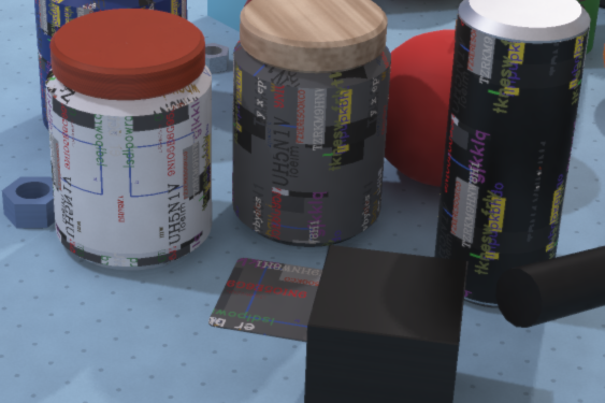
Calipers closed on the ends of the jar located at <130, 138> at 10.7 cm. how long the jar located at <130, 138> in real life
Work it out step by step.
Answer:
True size ~ 10.7 cm (your figure)
There's nothing to calculate: the length is 10.7 cm.
